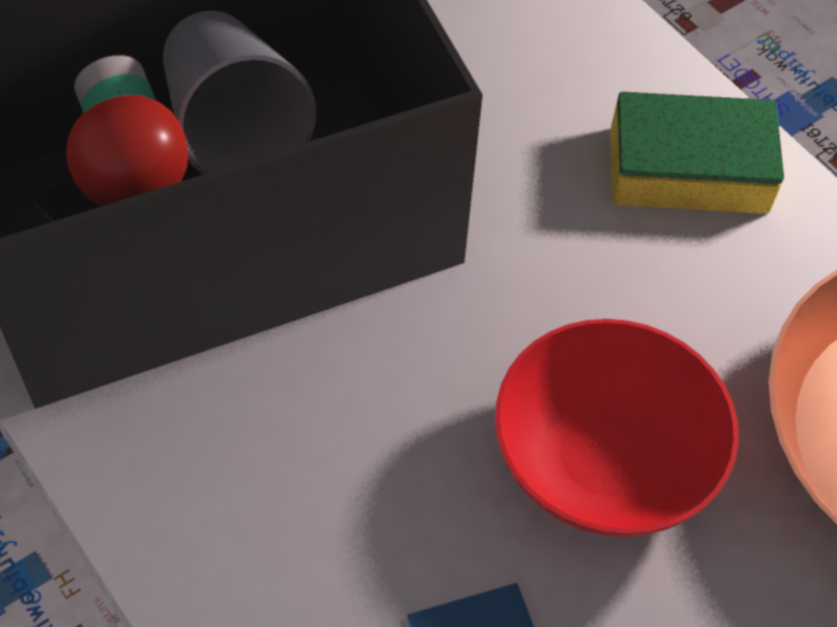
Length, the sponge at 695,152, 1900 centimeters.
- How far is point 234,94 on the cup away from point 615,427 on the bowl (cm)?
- 33.4 centimeters.
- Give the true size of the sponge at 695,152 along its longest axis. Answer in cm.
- 1900 centimeters can't be right. It looks like about 11.5 centimeters.
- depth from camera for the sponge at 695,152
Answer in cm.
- 94.3 centimeters.
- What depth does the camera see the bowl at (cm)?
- 87.5 centimeters.
